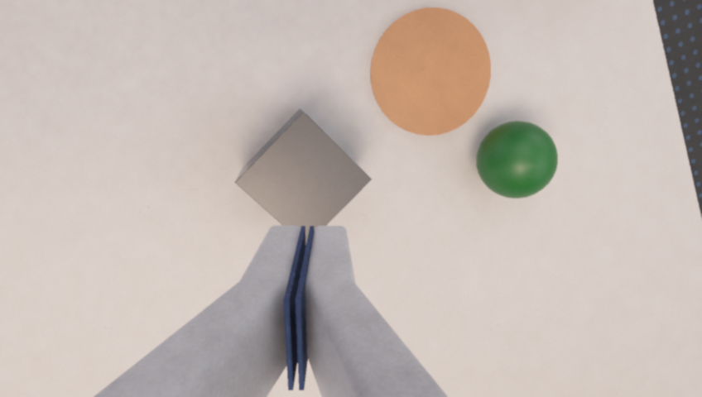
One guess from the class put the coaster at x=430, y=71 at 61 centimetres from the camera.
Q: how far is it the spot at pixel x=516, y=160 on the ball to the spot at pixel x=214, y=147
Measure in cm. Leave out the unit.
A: 21.2
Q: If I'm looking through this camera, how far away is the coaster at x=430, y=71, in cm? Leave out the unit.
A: 35.1
